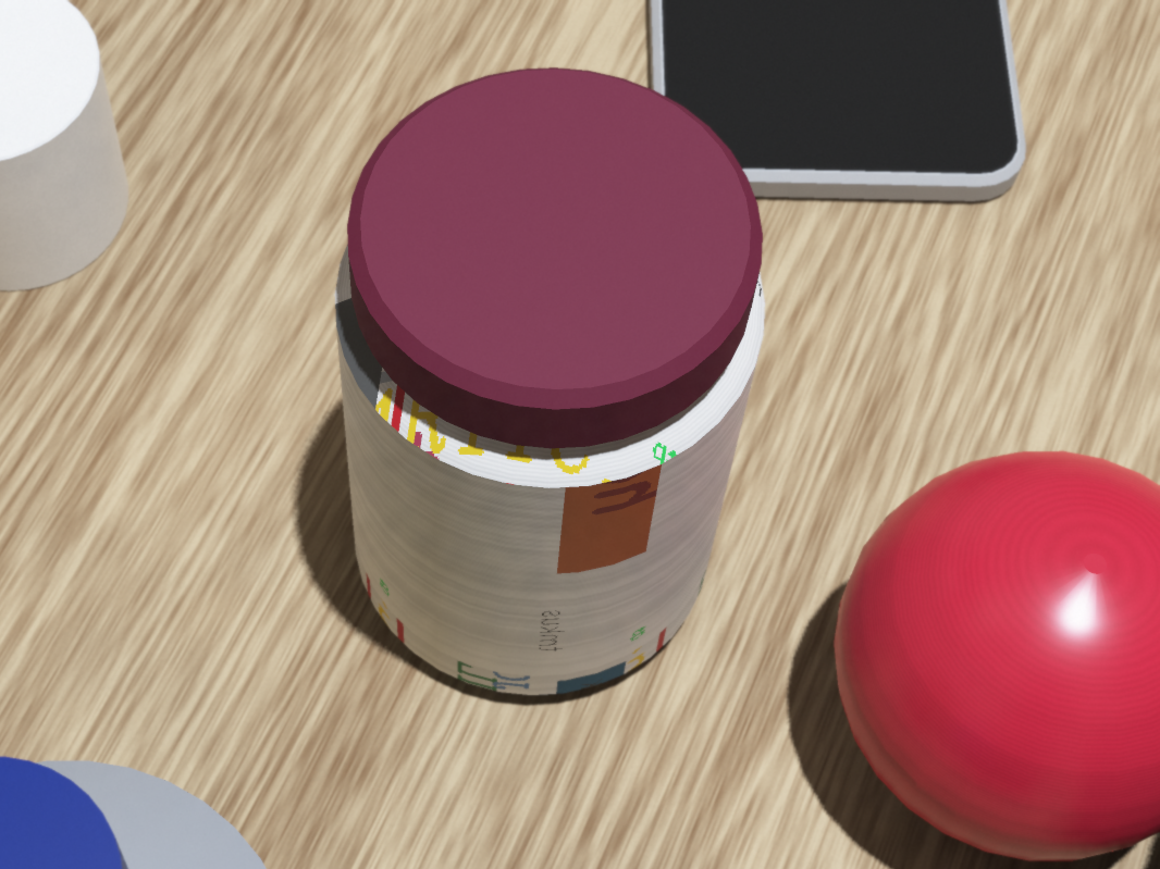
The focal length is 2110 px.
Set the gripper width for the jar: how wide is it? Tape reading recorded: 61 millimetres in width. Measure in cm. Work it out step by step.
Physical span ~ 6.1 cm (given)
So the width is 6.1 cm.
